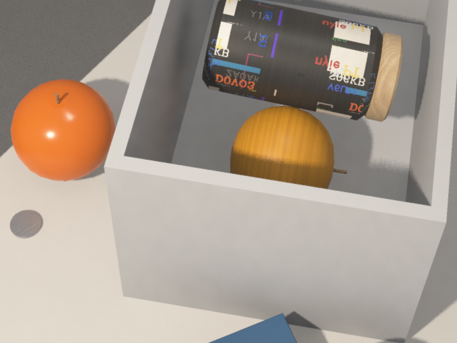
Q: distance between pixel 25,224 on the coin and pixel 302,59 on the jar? That's roughly 238 mm.
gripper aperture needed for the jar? Something like 68 mm.
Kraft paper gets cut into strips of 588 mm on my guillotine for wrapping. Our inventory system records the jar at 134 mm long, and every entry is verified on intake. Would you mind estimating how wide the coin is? 22 mm
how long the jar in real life 134 mm, as you mentioned.
